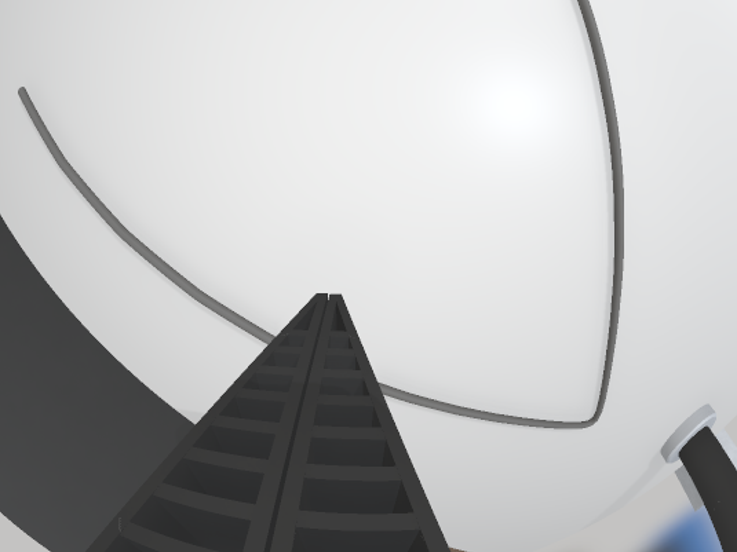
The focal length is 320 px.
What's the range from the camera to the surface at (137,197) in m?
It's about 0.114 m away.

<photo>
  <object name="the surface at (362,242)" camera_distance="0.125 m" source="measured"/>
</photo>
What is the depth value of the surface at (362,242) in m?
0.125 m.

